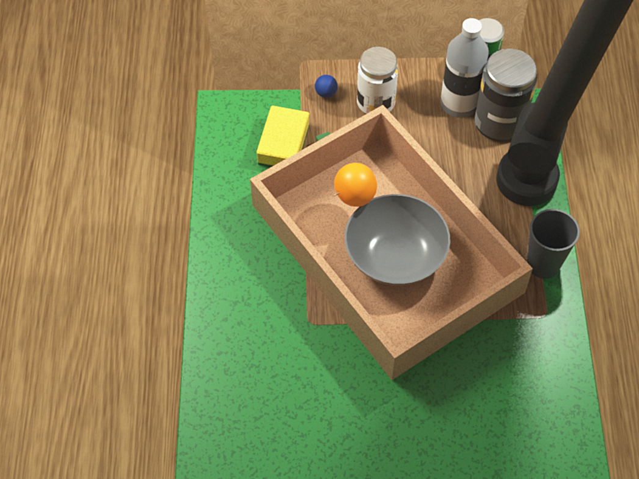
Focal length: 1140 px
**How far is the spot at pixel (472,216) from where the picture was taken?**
Roughly 1.77 meters from the viewpoint.

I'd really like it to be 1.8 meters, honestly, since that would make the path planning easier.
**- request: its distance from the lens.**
1.77 meters or so.

